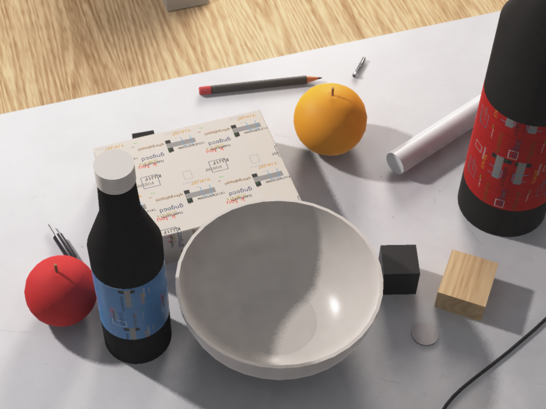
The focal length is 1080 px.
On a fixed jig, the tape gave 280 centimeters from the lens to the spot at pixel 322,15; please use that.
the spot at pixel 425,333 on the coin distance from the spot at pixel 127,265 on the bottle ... 37.2 centimeters
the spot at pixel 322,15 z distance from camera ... 280 centimeters
